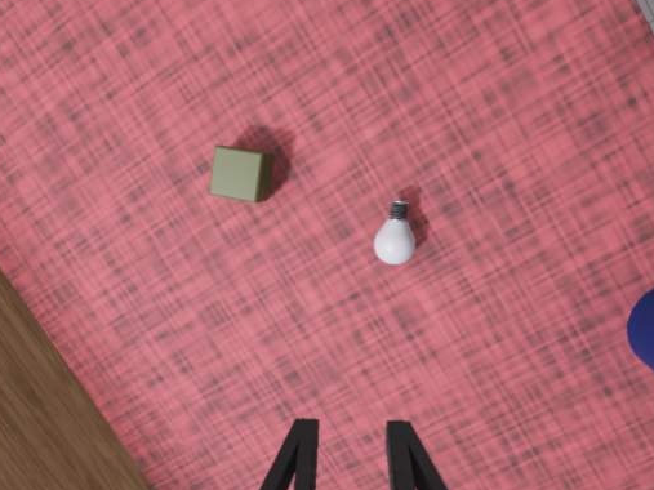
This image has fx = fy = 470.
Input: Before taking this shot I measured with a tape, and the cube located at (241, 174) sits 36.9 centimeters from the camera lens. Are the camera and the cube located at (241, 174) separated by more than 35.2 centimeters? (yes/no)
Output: yes
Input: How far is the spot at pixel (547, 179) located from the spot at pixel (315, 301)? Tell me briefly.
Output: 21.7 centimeters
